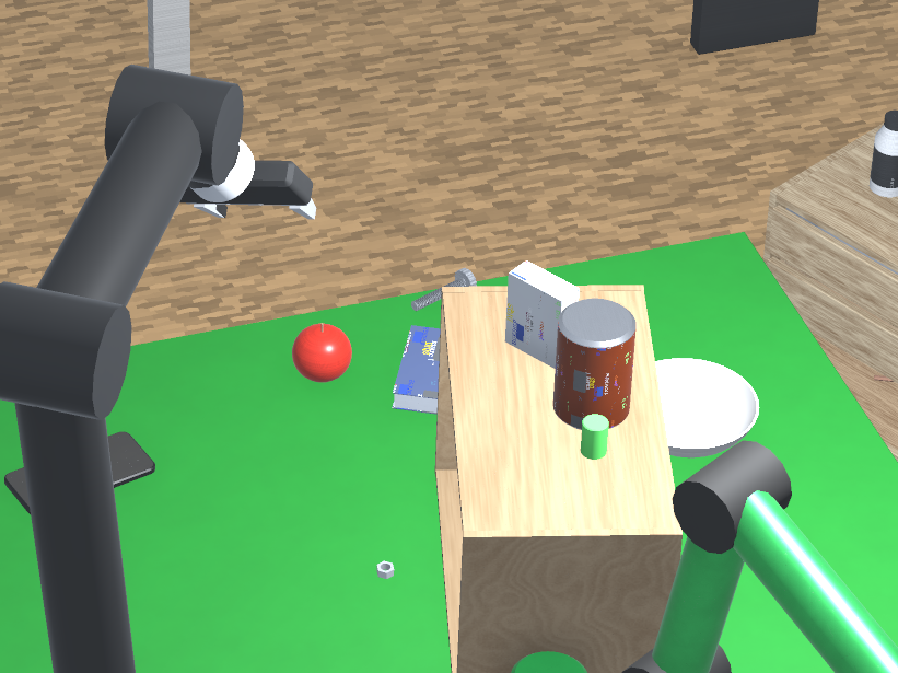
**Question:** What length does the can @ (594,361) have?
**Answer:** I'd say 11 centimeters.

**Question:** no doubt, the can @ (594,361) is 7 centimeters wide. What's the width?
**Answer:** The answer is 7 centimeters.

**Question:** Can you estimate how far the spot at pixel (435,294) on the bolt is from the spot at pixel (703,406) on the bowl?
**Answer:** Straight line: 32 centimeters.

